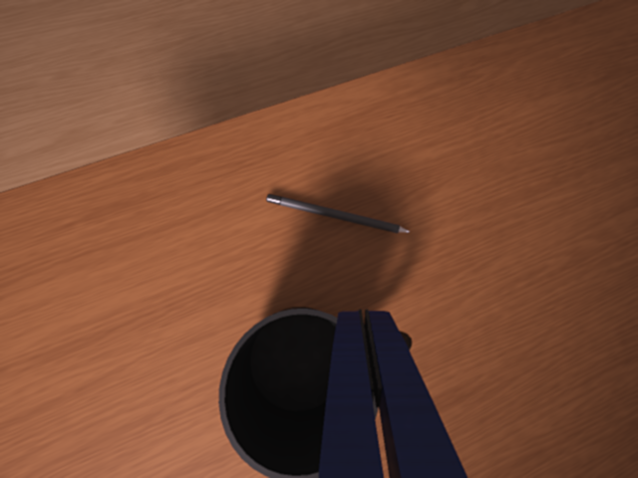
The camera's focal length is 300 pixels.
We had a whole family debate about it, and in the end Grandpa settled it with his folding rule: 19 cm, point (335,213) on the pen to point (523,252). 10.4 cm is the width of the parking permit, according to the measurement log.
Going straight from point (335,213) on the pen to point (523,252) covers 19 cm.
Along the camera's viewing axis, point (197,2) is 105.2 cm out.
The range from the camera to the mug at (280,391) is 25 cm.
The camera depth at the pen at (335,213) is 28.1 cm.
